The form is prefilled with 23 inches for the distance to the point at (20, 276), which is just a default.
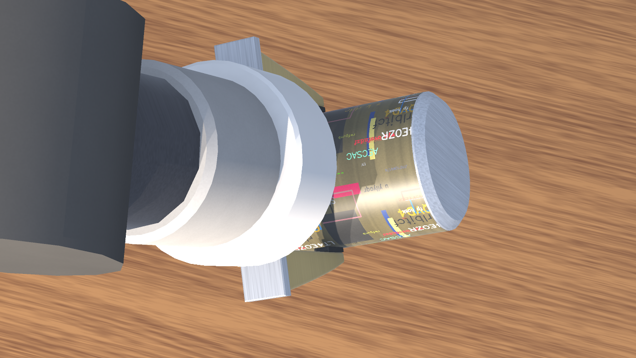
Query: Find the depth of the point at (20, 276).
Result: 34.6 inches
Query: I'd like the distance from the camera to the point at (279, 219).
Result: 23.1 inches
